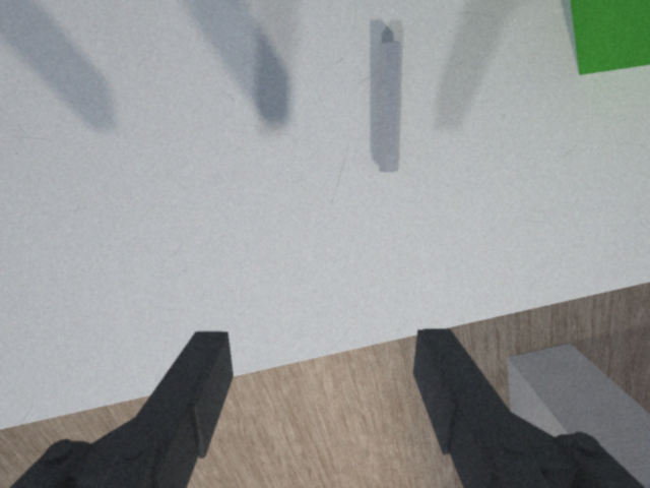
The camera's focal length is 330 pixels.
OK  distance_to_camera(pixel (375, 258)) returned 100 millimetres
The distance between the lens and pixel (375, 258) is 100 millimetres.
